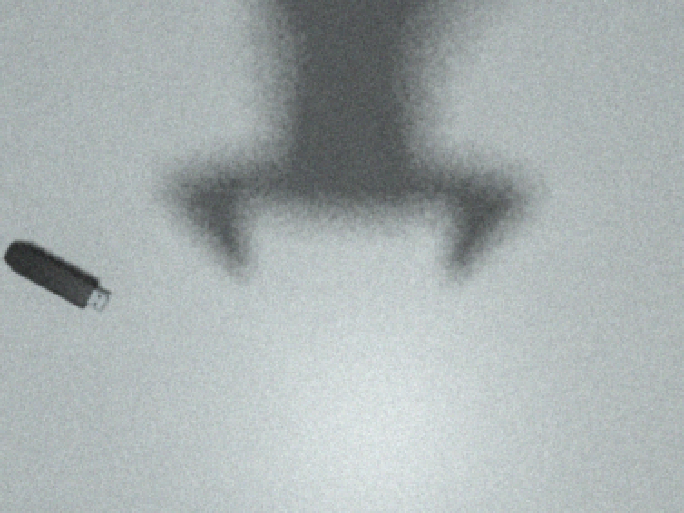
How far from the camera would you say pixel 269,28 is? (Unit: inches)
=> approximately 11.2 inches
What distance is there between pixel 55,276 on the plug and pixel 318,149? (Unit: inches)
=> approximately 4.8 inches
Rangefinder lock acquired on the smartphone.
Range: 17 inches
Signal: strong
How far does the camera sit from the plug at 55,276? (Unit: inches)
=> approximately 11.2 inches
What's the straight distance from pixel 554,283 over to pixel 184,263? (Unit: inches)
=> approximately 6.2 inches
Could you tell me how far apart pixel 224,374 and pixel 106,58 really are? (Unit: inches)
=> approximately 5.5 inches
